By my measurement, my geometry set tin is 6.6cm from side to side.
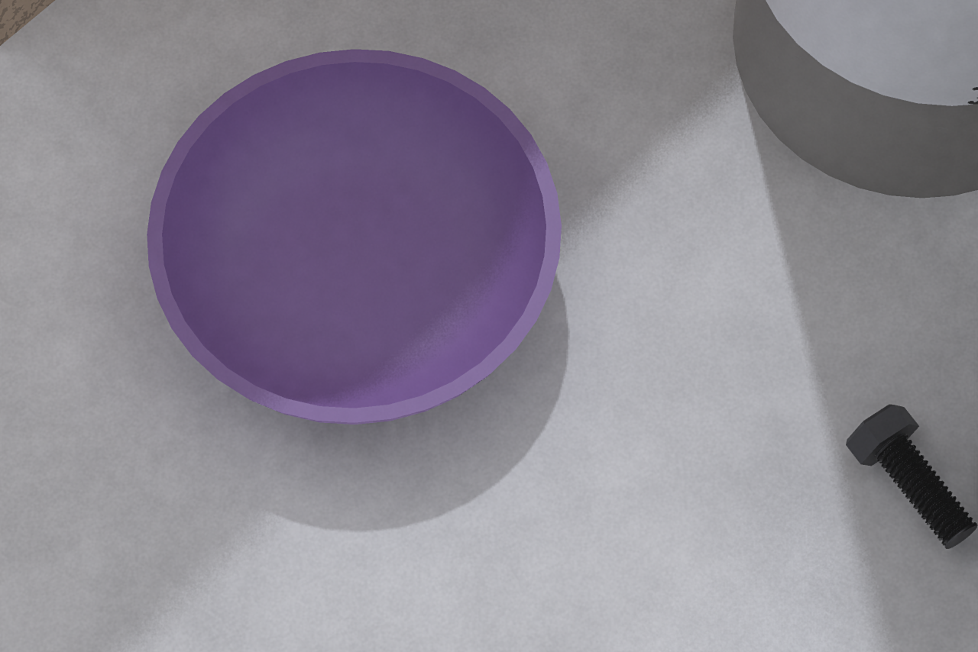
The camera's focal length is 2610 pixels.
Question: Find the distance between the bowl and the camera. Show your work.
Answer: True span ≈ 8.1 cm
Opposite edges: (148, 224), (559, 248)
Span in the image = √((559 - 148)² + (248 - 224)²) = 412 px
Depth = focal length × true span / span in the image = 2610 × 8.1 / 412 = 51.3 cm
